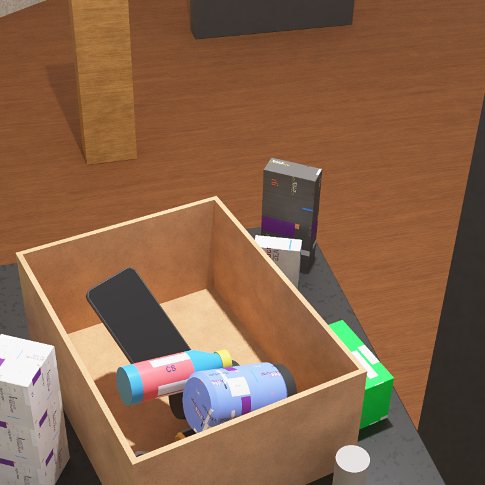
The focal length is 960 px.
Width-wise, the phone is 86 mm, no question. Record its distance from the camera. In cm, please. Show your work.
Actual size ≈ 8.6 cm (as stated)
Edge pixels: (113, 337), (160, 305)
Apparent size = √((160 − 113)² + (337 − 305)²) = 57 px
Distance = focal length × actual size / apparent size = 960 × 8.6 / 57 = 144.8 cm
